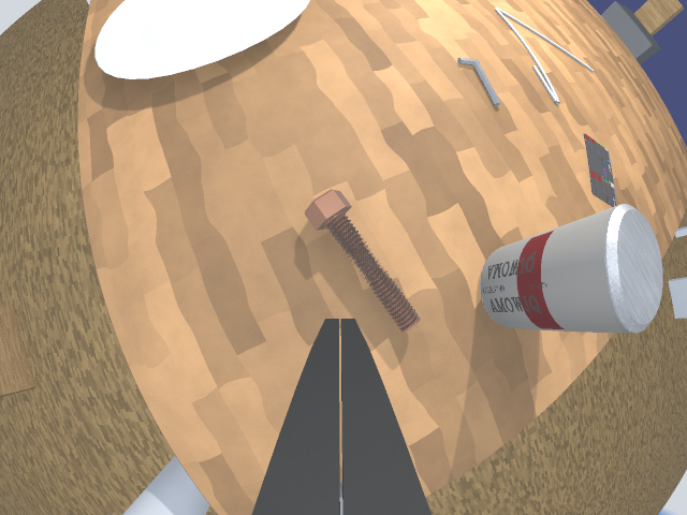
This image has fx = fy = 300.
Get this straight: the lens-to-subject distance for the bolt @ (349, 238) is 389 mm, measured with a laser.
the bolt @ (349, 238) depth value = 389 mm
